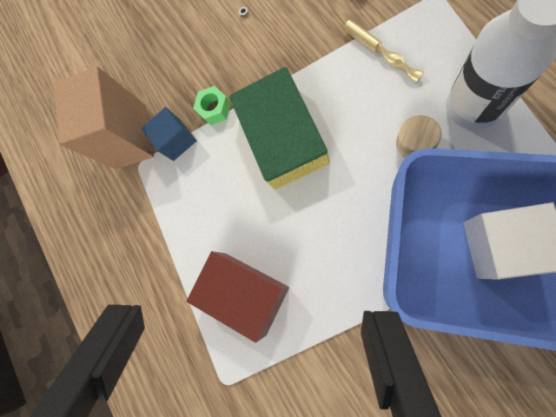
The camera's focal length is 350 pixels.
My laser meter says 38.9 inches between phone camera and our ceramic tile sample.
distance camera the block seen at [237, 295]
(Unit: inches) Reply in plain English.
Somewhere near 11.9 inches.
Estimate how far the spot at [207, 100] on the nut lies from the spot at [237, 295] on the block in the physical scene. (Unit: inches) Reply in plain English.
Just about 8.3 inches.
